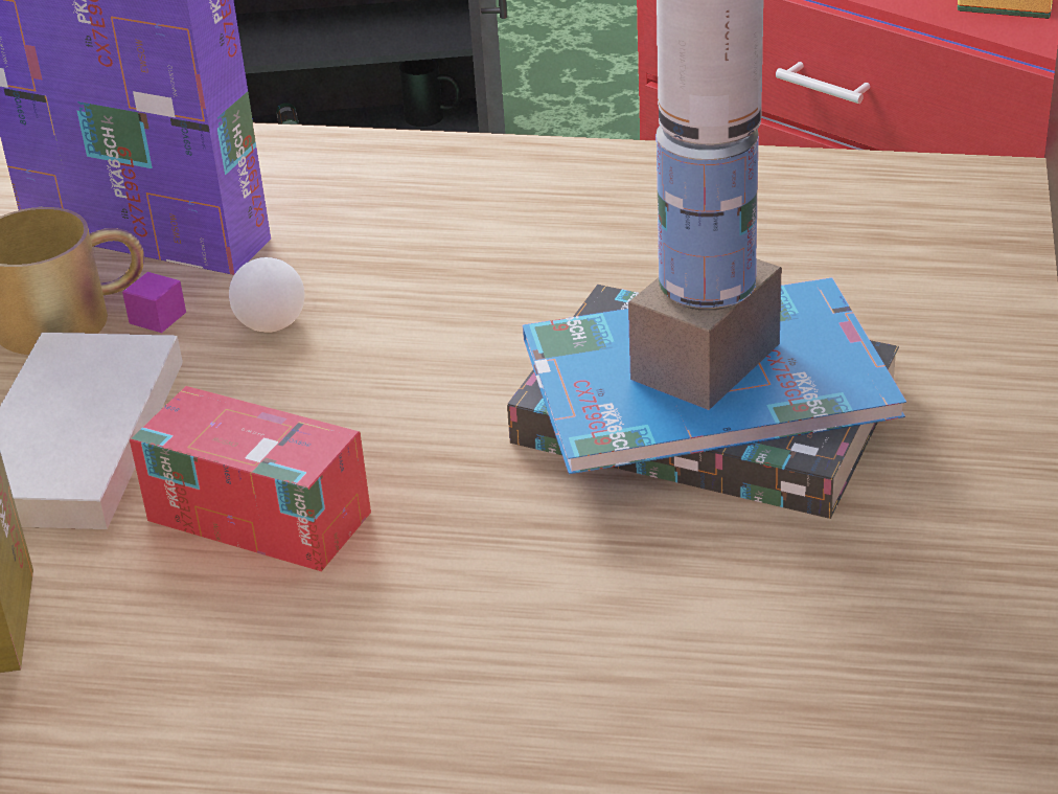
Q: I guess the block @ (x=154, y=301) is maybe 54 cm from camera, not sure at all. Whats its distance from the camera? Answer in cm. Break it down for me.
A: Physical size: about 4.3 cm
Edge pixels: (126, 307), (182, 296)
Apparent size = sqrt((182 - 126)^2 + (307 - 296)^2) = 57 px
Focal length: about 1900 px
Distance from the camera = focal length * physical size / apparent size = 1900 * 4.3 / 57 = 143.3 cm
